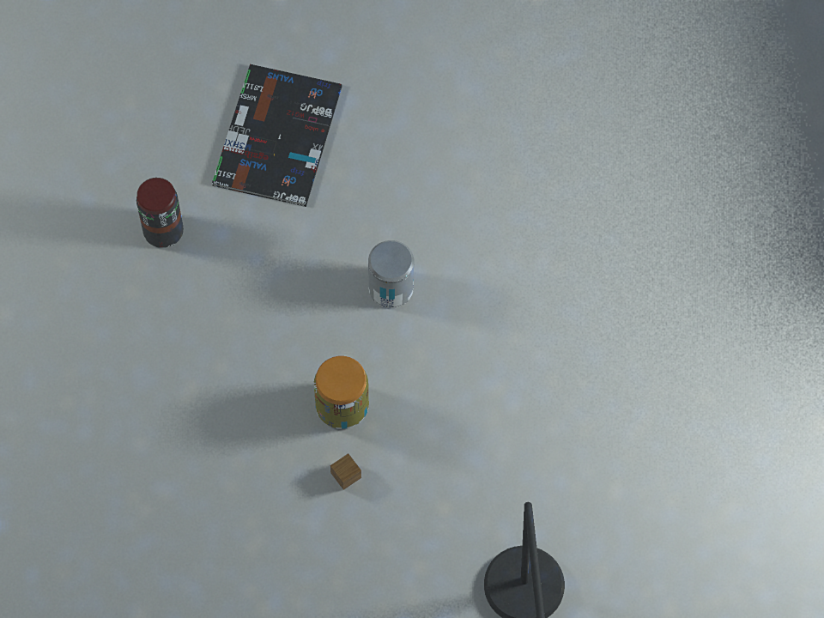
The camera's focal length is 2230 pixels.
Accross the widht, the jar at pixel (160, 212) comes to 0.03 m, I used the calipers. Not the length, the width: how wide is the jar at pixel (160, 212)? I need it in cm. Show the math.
Physical size = 3.0 cm (your figure)
No estimate is needed, so the answer is 3.0 cm.
